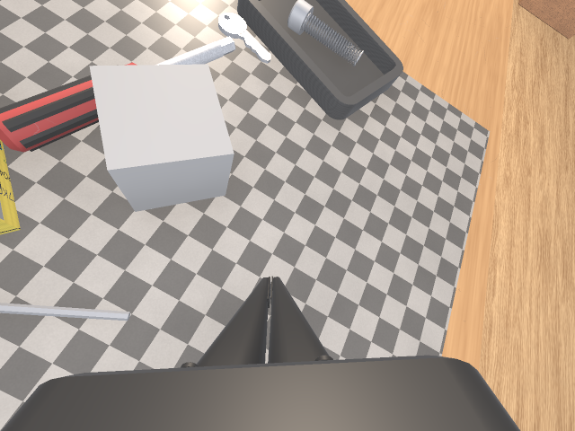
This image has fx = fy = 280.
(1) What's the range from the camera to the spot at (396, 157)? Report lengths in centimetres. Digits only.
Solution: 19.6
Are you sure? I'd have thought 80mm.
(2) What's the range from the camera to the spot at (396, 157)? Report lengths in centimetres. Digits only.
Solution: 19.6
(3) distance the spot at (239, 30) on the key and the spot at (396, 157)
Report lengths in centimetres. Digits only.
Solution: 13.8
